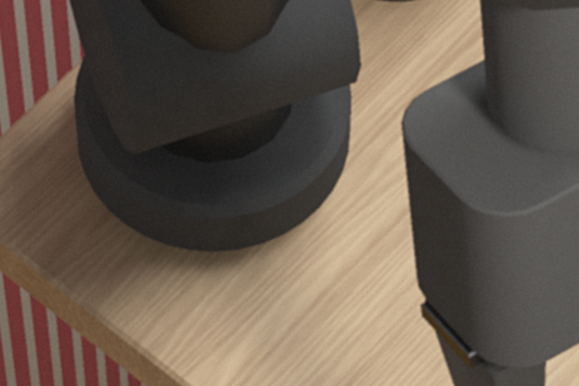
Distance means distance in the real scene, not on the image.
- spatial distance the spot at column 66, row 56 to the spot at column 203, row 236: 0.34 metres.
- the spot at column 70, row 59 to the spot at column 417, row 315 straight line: 0.38 metres.
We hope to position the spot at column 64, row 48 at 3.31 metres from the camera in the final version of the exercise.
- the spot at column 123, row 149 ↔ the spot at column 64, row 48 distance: 0.32 metres.
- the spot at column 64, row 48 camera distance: 1.84 metres.
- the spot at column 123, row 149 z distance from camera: 1.52 metres.
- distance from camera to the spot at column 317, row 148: 1.52 metres.
